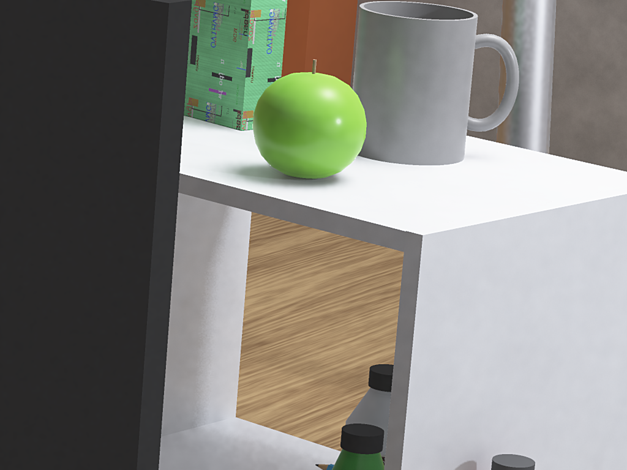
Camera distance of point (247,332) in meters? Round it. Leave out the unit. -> 2.7
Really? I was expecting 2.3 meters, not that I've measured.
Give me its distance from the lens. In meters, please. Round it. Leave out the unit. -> 2.7
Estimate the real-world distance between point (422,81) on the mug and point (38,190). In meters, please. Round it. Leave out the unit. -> 0.7
